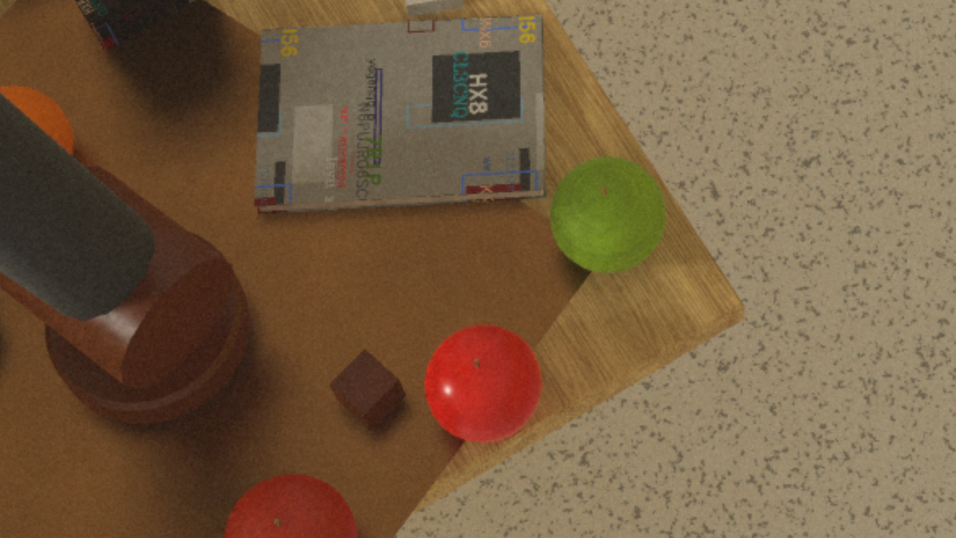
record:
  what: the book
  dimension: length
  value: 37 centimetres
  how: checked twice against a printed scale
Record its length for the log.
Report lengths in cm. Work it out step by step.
Physical span ≈ 37.0 cm (your figure)
So the length is 37.0 cm.
